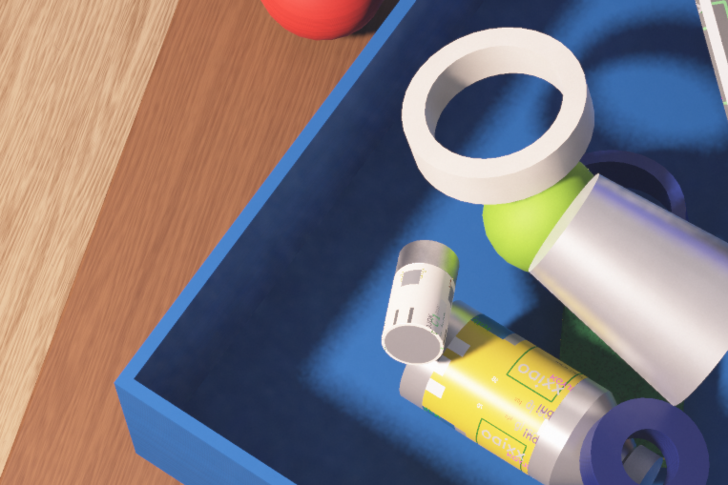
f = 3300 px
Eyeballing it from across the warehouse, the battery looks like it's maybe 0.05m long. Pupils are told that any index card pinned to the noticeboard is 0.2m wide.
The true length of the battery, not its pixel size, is 0.07m.
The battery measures 0.03m across.
